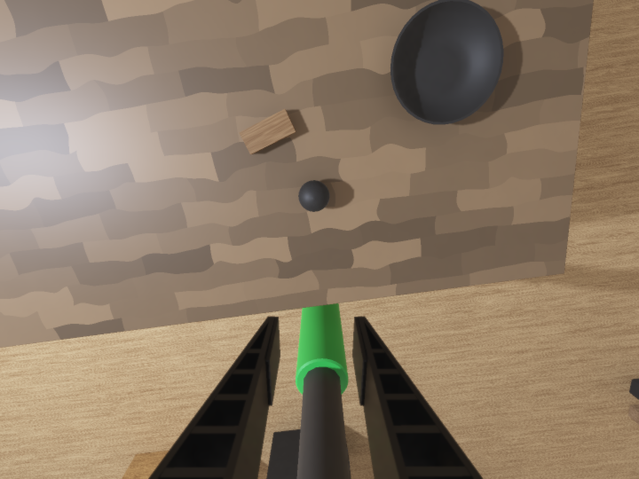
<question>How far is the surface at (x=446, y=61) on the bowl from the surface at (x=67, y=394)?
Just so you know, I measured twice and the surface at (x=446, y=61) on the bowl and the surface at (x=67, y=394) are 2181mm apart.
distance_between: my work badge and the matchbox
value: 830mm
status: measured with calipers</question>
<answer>2181mm.</answer>
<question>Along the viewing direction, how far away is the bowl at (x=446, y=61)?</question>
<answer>365mm.</answer>
